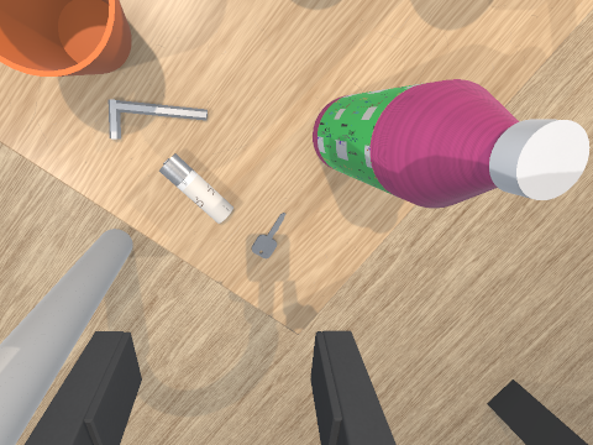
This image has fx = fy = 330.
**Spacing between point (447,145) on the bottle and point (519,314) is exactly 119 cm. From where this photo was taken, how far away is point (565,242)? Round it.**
106 cm

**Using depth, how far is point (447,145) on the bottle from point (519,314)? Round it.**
119 cm

